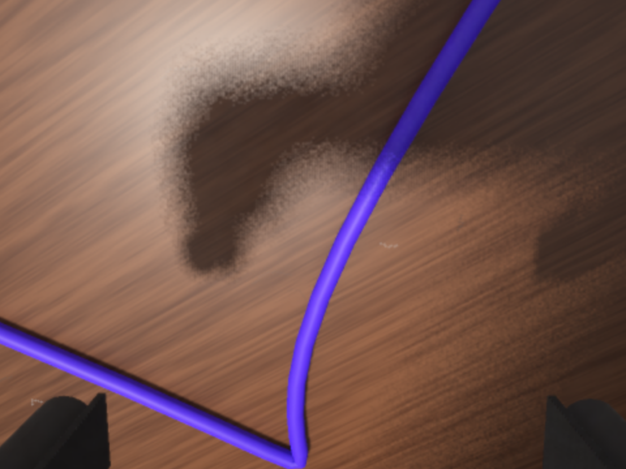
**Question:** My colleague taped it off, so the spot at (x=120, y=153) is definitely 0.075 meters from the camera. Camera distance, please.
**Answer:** 0.075 meters

